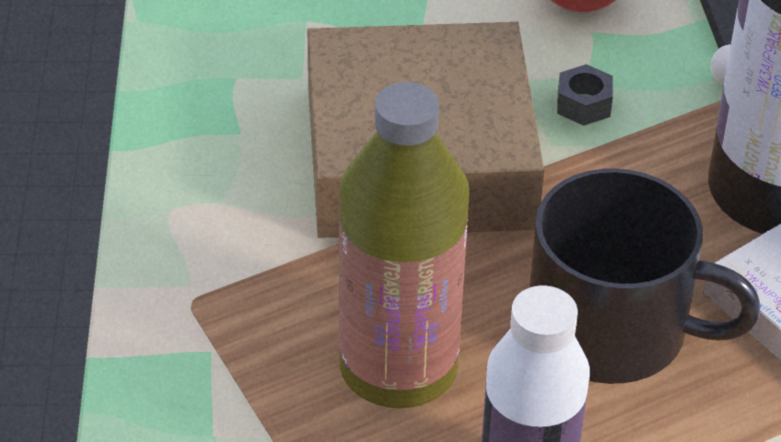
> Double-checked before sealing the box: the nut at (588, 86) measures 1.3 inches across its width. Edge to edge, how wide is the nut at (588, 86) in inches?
1.3 inches
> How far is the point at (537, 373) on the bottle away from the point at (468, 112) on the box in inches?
10 inches
